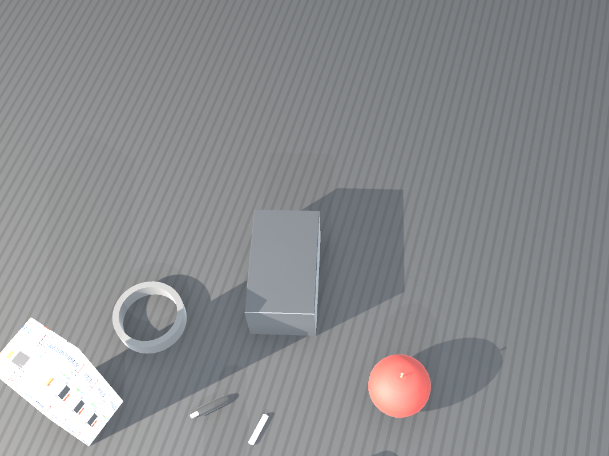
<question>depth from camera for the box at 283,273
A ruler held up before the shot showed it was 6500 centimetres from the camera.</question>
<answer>About 98.2 centimetres, going by the photo. Is 6500 centimetres a typo?</answer>
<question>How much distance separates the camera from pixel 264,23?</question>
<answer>128.8 centimetres</answer>
